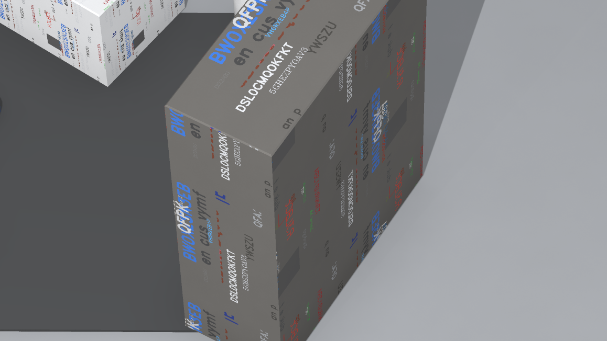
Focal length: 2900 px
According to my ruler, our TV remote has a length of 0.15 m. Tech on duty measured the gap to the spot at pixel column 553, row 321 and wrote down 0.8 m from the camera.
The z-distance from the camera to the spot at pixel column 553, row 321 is 0.8 m.
